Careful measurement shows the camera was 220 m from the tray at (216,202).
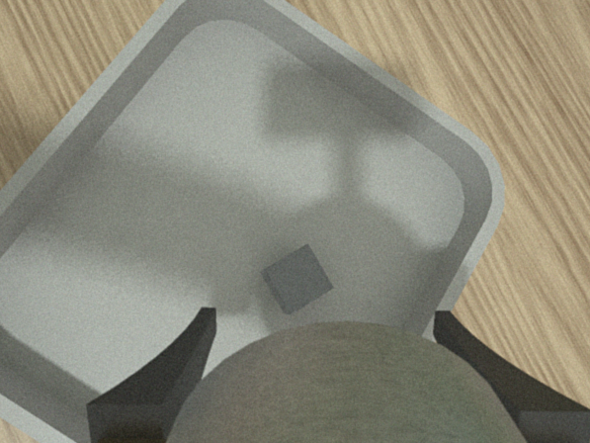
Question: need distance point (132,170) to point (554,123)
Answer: 232 mm.

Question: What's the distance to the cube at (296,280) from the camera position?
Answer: 198 mm.

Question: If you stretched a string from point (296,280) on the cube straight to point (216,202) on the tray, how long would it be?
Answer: 56 mm.

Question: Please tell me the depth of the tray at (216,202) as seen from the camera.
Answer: Roughly 221 mm. The 220 m figure must have the wrong number or unit.

